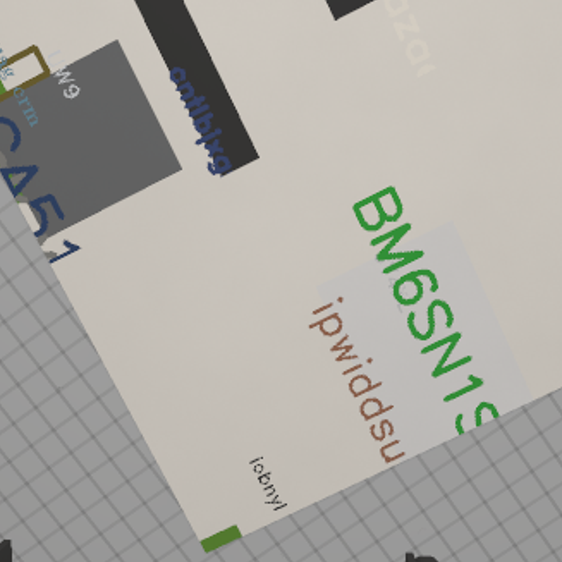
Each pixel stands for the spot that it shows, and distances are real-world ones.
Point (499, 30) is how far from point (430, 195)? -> 0.049 m
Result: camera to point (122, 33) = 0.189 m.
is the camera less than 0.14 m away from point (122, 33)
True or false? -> false
